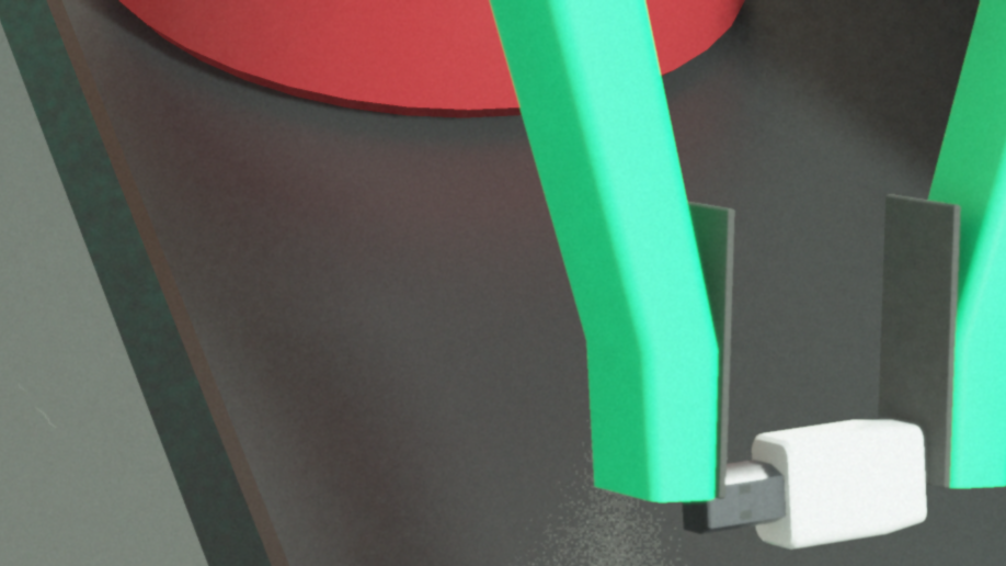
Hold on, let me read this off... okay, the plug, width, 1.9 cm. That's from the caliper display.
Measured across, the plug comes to 1.9 cm.
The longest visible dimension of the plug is 4.2 cm.
